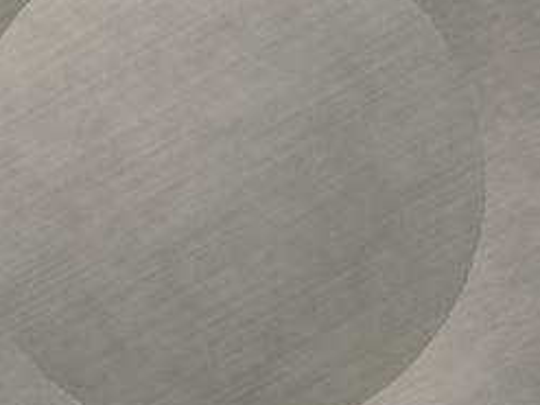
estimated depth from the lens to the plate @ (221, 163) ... 284 millimetres.
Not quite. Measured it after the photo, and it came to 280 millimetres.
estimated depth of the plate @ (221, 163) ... 280 millimetres.
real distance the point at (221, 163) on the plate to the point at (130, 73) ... 37 millimetres.
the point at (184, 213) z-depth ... 281 millimetres.
